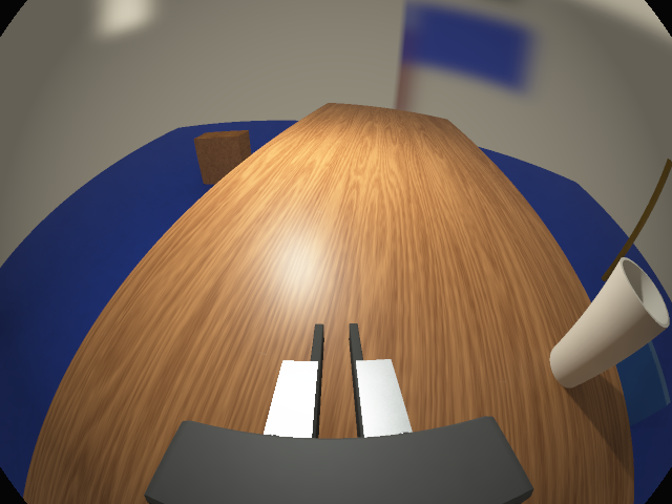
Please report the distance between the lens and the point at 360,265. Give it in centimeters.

The range from the camera to the point at 360,265 is 23.7 cm.

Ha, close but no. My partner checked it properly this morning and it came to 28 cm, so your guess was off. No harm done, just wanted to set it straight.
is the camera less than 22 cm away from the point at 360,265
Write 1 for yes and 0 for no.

0

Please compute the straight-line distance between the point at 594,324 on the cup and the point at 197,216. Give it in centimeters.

A straight line from the point at 594,324 on the cup to the point at 197,216 would be 50.5 cm long.

